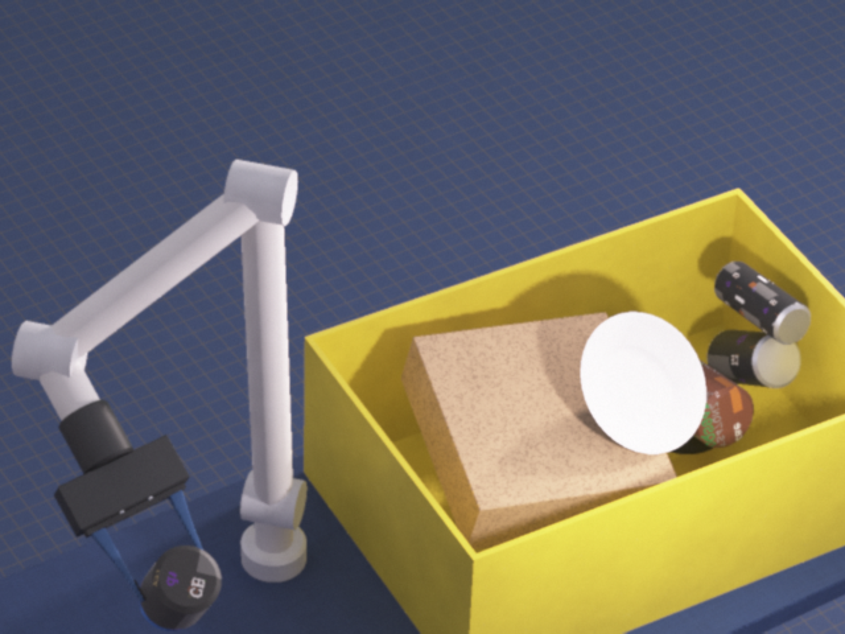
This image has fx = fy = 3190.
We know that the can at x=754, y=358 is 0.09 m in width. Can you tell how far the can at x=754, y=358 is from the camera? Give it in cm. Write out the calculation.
Real span = 9.0 cm (as stated)
Edge pixels: (750, 385), (756, 331)
Apparent span = √((756 − 750)² + (385 − 331)²) = 54 px
Depth = focal length × real span / apparent span = 3190 × 9.0 / 54 = 531.7 cm
